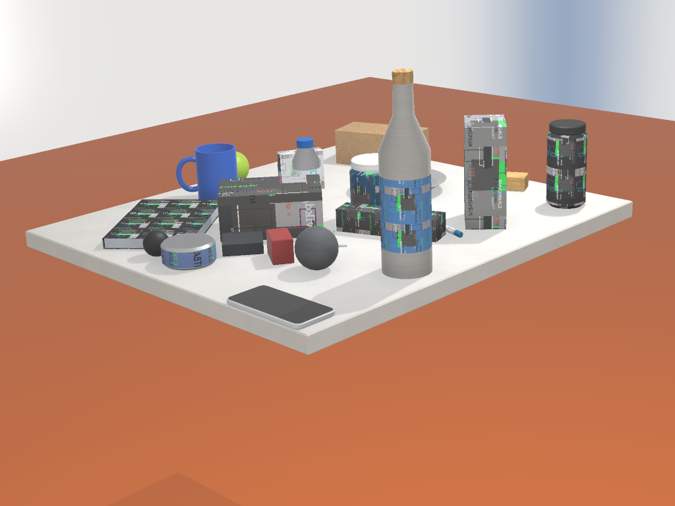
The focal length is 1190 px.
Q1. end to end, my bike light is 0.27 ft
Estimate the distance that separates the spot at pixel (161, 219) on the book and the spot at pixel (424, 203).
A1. 1.7 ft

